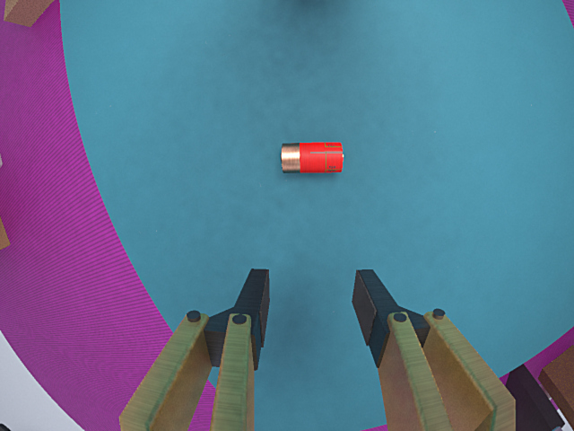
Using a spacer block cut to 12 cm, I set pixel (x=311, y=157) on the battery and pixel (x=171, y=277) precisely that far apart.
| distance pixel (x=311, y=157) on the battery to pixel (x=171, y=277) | 12 cm |
